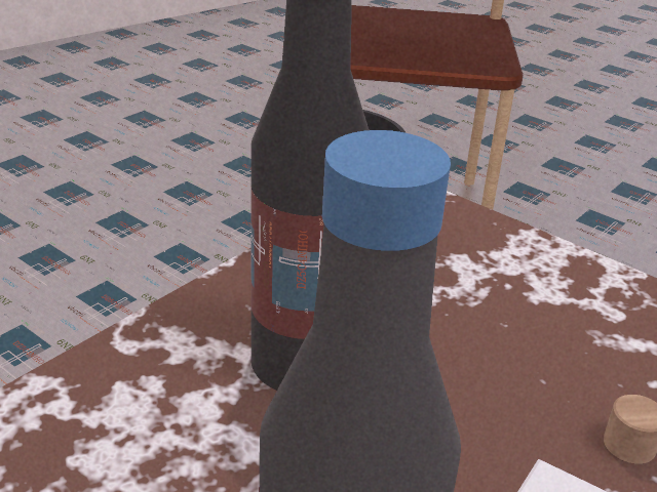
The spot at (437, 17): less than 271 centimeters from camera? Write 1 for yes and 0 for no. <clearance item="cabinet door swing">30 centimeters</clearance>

1

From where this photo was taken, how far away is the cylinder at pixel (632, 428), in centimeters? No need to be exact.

43

